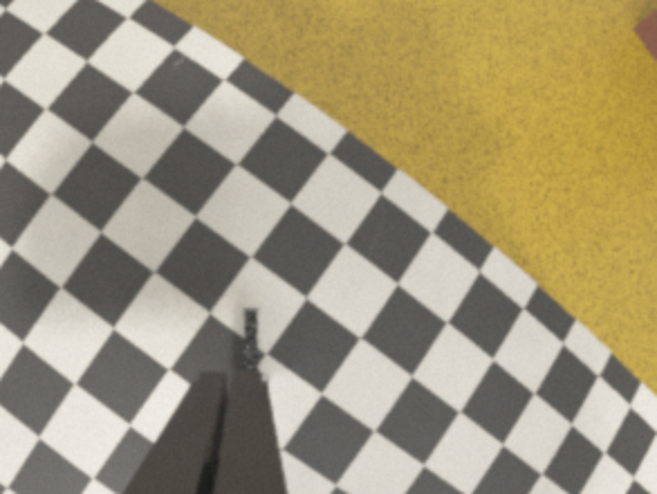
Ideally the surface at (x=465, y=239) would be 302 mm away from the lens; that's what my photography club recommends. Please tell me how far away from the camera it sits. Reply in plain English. The surface at (x=465, y=239) sits about 140 mm away.
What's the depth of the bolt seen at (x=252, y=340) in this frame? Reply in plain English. It's 121 mm away.
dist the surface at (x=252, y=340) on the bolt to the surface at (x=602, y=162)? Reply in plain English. About 1020 mm, straight-line.
